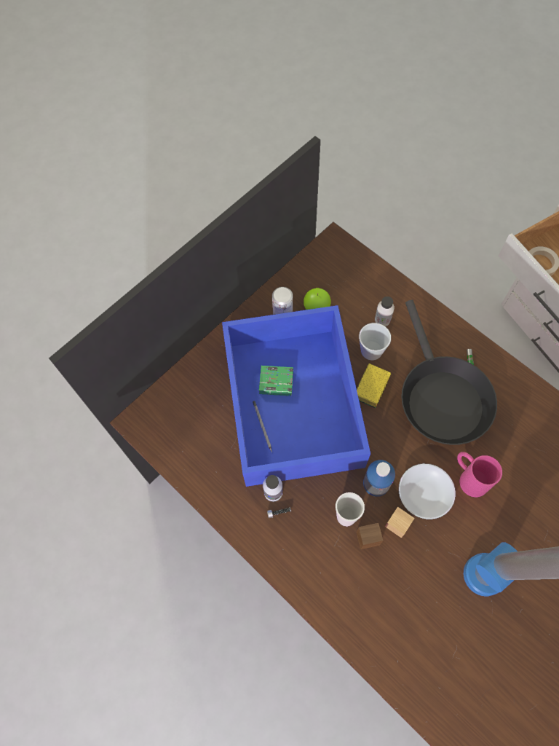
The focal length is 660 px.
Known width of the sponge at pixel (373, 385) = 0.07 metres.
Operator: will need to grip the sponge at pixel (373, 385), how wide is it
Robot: 0.07 metres.
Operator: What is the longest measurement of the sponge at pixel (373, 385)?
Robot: 0.12 metres.
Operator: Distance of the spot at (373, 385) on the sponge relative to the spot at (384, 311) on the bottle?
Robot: 0.23 metres.
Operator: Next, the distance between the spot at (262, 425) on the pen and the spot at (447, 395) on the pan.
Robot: 0.56 metres.
